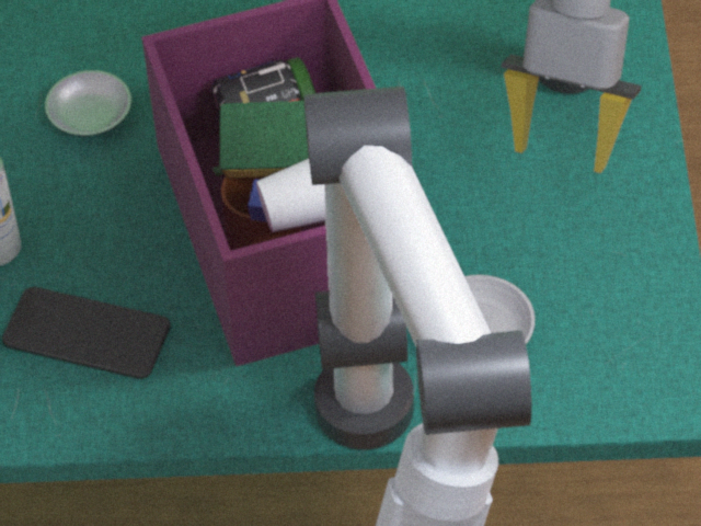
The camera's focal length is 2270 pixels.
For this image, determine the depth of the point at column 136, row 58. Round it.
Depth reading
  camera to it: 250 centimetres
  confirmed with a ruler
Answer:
250 centimetres
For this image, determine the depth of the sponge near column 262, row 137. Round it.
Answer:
224 centimetres
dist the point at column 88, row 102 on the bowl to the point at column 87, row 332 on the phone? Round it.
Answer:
31 centimetres
